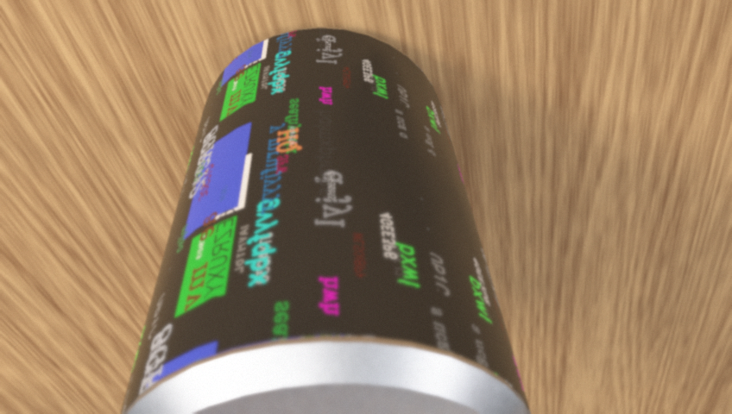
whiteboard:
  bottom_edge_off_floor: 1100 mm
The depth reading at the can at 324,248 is 96 mm.
